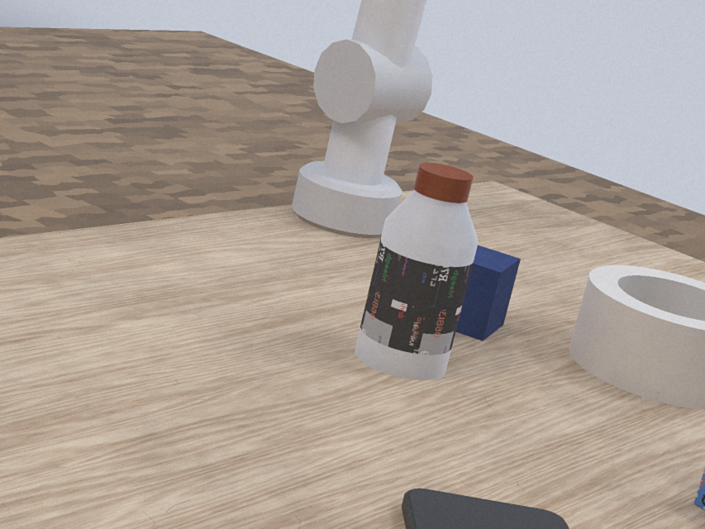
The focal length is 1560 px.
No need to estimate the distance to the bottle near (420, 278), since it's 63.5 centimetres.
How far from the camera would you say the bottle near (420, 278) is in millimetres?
635

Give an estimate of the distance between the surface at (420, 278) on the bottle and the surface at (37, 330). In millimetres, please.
154

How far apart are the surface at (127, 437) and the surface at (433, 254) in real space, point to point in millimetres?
160

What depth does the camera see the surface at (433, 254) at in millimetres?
632

